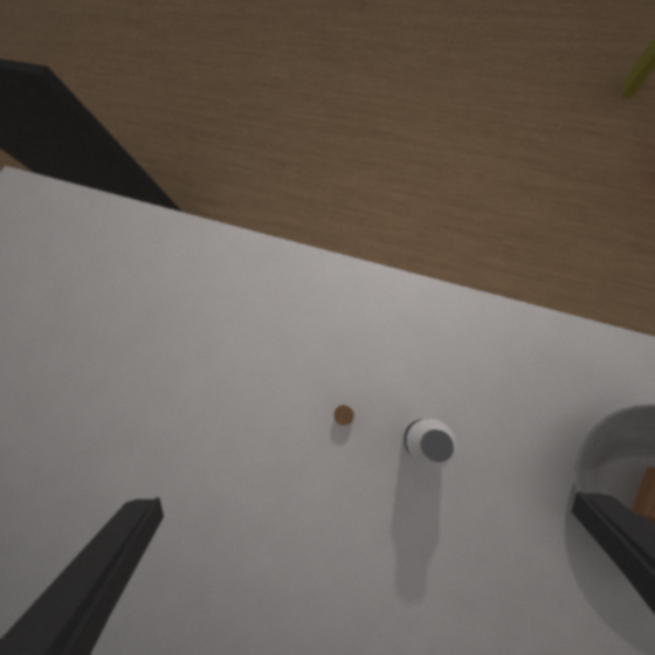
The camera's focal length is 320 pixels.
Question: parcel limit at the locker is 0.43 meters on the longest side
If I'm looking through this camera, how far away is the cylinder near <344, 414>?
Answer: I'd say 0.418 meters.

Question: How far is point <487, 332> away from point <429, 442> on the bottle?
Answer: I get 0.206 meters.

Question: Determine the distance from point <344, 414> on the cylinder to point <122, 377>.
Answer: Estimated: 0.359 meters.

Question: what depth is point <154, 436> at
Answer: 0.47 meters or so.

